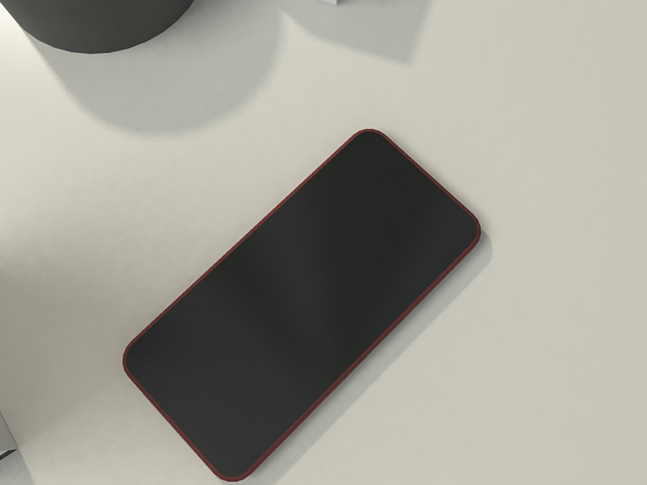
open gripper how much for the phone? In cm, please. 7.4
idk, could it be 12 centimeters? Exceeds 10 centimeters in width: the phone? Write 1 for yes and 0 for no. 0
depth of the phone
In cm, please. 27
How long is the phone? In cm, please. 15.4
